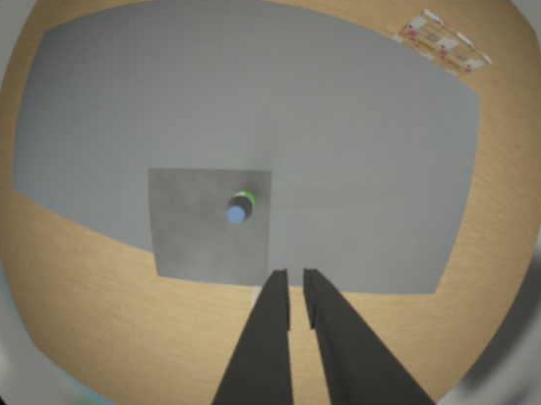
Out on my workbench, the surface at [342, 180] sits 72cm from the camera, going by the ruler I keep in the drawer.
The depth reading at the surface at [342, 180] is 72cm.
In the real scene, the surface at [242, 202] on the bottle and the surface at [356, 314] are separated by 48.1cm, point to point.
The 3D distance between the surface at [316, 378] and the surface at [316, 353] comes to 64.8cm.
